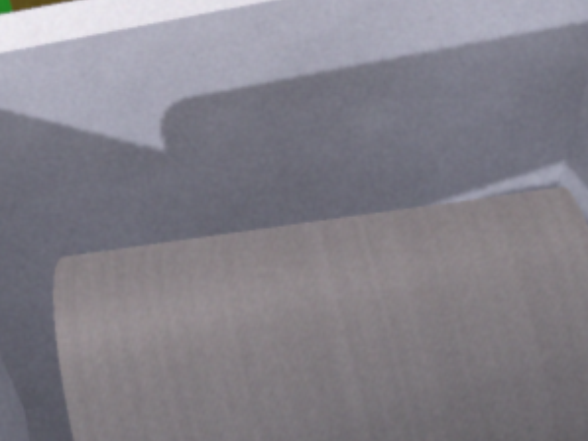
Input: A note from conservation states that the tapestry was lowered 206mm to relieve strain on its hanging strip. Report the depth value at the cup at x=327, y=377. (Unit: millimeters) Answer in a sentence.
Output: The camera is 323mm from the cup at x=327, y=377.
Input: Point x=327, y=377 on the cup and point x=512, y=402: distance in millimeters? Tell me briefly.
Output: Somewhere around 39mm.
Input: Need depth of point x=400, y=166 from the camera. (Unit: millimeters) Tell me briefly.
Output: Looks like 460mm.
